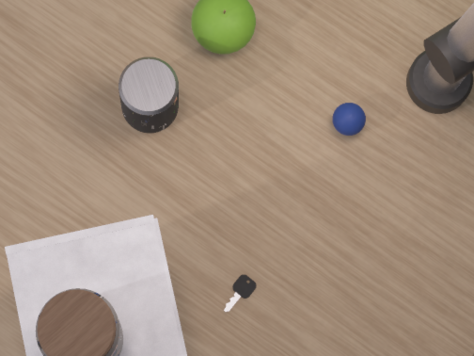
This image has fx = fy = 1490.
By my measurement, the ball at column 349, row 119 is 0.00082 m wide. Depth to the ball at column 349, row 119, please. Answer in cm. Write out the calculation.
0.00082 m can't be right, so I'll go by the picture.
Actual span: about 4.2 cm
Endpoints: (332, 119), (365, 119)
Span in pixels = 365 - 332 = 33 px
Depth = focal length * actual span / span in pixels = 1490 * 4.2 / 33 = 189.6 cm
